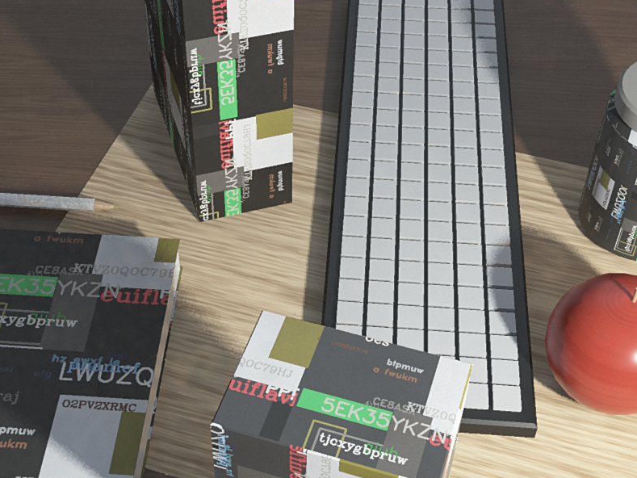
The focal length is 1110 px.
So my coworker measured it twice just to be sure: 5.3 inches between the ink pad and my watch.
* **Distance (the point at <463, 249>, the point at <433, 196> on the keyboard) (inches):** 2.1
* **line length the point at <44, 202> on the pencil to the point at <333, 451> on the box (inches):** 15.2
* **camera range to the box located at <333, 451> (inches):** 18
